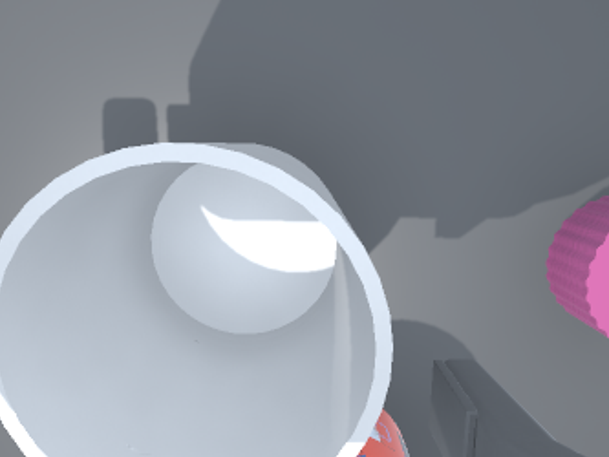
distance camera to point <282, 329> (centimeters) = 19
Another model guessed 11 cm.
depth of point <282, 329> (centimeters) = 19
